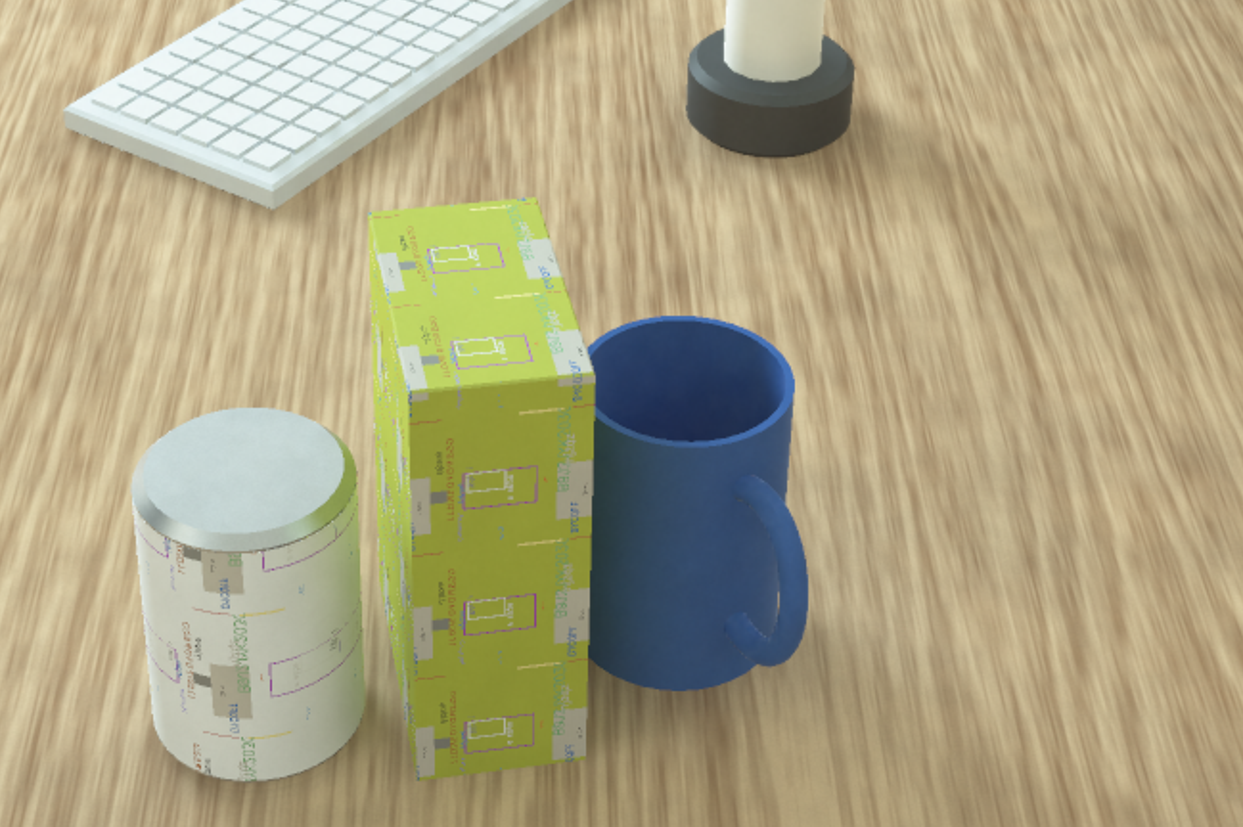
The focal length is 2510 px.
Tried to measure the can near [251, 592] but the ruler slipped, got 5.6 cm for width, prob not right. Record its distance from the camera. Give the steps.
Real span ≈ 7.2 cm
Edge pixels: (142, 605), (359, 584)
Apparent span = √((359 - 142)² + (605 - 584)²) = 218 px
Distance from the camera = focal length × real span / apparent span = 2510 × 7.2 / 218 = 82.9 cm
